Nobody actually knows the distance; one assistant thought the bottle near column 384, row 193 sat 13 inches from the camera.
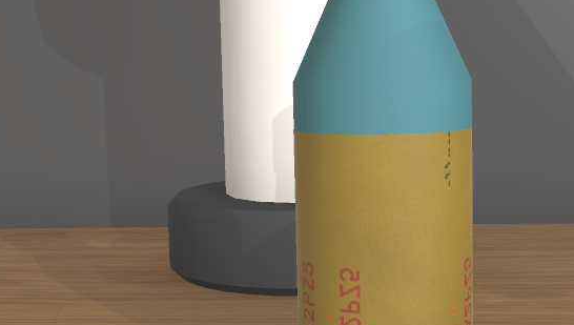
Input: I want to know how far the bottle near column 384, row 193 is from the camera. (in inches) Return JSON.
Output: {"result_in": 11.3}
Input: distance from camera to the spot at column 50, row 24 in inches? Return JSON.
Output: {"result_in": 24.6}
